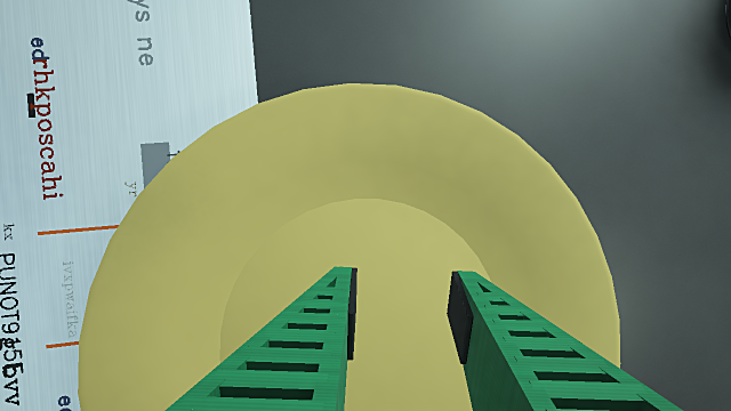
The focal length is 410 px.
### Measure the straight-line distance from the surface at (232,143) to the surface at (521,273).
About 164 millimeters, straight-line.

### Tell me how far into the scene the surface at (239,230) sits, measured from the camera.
The surface at (239,230) sits about 205 millimeters away.

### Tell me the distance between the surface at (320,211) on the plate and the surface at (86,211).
Approximately 115 millimeters.

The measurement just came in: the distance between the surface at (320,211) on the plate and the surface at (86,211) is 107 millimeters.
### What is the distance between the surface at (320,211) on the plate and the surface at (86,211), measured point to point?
No need to estimate: it's 107 millimeters.

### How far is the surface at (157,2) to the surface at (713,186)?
313 millimeters

